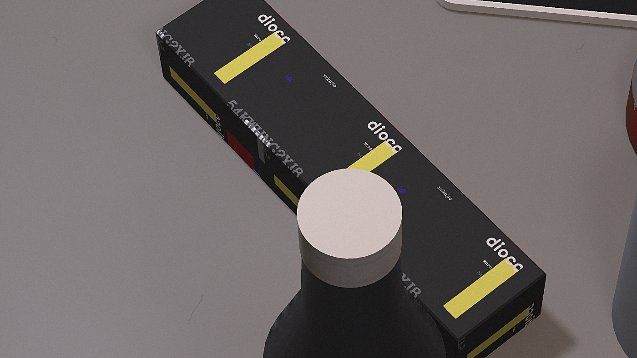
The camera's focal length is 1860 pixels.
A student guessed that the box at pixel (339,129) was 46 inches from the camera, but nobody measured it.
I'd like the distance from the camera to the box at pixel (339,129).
30.6 inches
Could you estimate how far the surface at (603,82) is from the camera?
32.7 inches
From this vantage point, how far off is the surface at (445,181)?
30.1 inches
